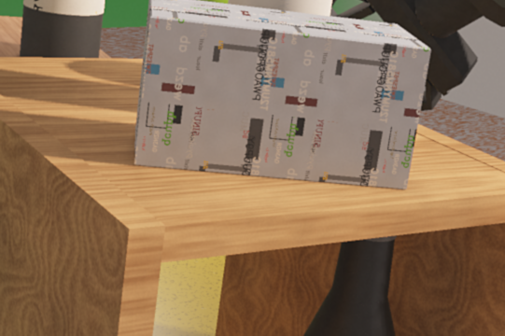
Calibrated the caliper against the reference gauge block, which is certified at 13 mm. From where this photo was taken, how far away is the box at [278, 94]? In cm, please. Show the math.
Physical span: about 13.5 cm
Endpoints: (141, 80), (420, 109)
Span in pixels = sqrt((420 - 141)^2 + (109 - 80)^2) = 281 px
Focal length: about 1020 px
Depth = focal length * physical span / span in pixels = 1020 * 13.5 / 281 = 49.0 cm
